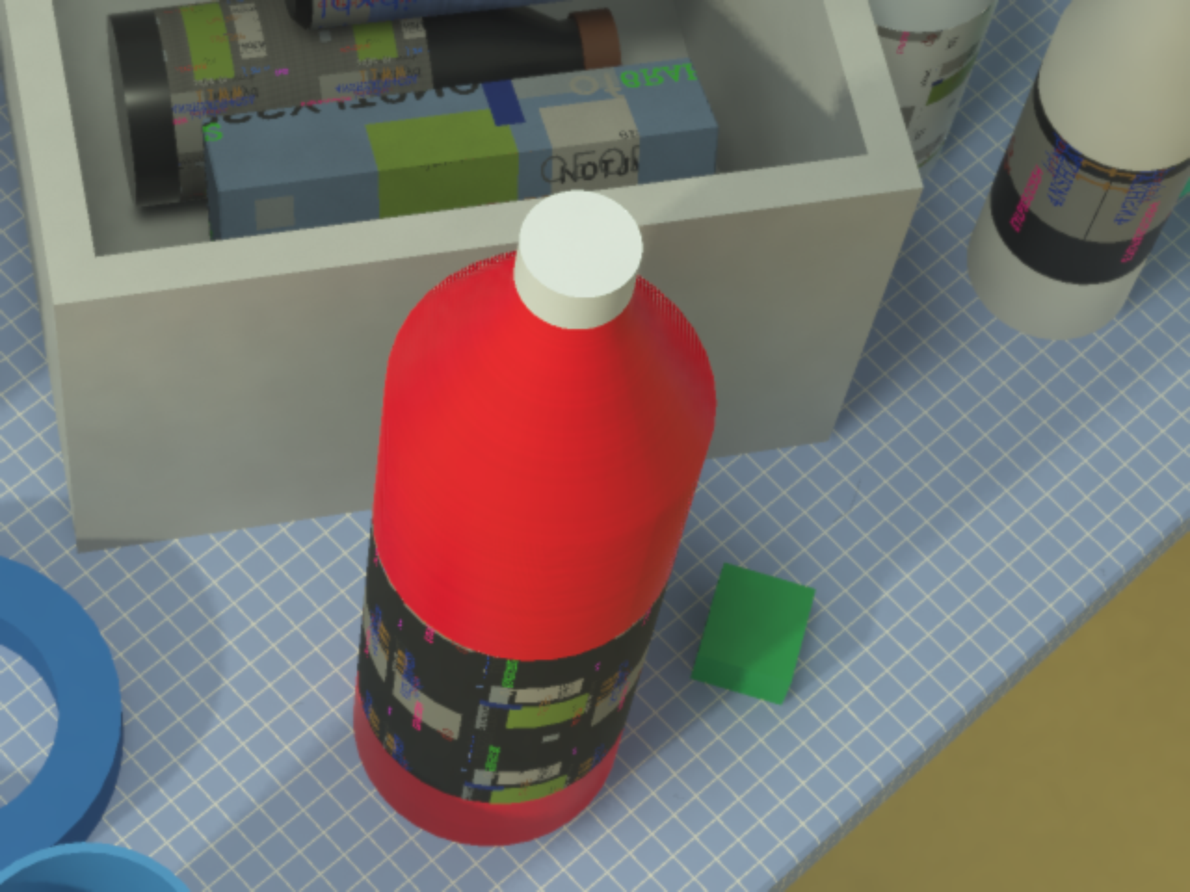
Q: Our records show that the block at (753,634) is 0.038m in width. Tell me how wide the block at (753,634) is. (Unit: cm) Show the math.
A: Real size ≈ 3.8 cm (as stated)
There's nothing to calculate: the width is 3.8 cm.
